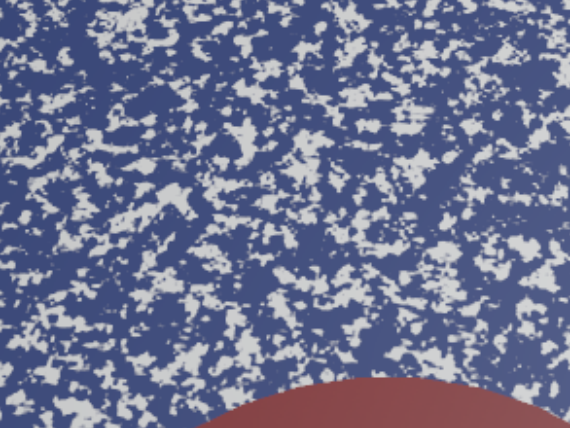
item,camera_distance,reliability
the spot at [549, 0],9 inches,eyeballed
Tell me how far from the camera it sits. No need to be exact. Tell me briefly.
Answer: The spot at [549, 0] sits 12 inches from the camera.
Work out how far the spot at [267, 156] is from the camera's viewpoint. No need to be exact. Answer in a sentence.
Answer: The camera is separated from the spot at [267, 156] by 11 inches.
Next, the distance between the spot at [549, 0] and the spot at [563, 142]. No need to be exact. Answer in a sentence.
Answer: The direct distance between the spot at [549, 0] and the spot at [563, 142] works out to 2 inches.
